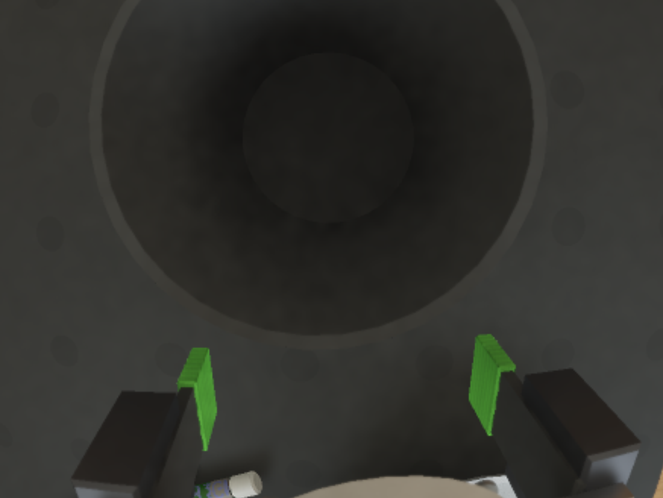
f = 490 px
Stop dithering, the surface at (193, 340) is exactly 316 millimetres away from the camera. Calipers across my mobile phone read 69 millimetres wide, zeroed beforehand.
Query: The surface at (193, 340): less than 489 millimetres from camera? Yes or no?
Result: Yes
